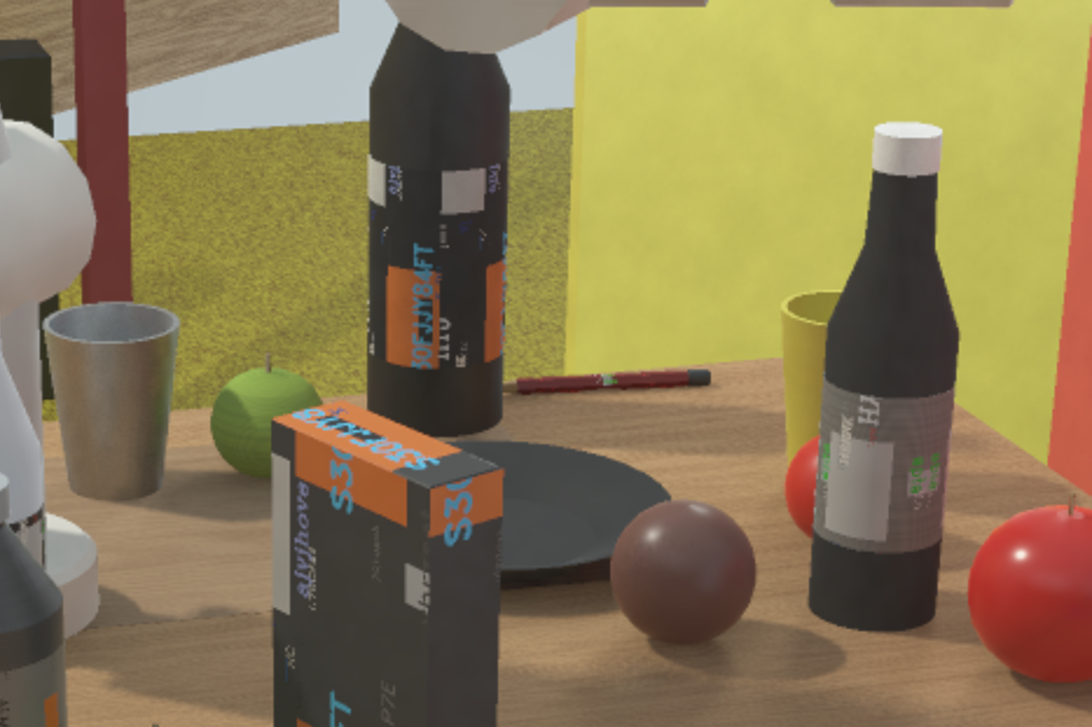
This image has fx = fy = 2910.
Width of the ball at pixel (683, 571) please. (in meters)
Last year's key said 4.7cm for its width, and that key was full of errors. Roughly 0.065 meters
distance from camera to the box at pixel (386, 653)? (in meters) Roughly 1.08 meters
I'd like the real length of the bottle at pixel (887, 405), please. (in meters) Roughly 0.234 meters
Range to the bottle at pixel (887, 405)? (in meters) Roughly 1.314 meters
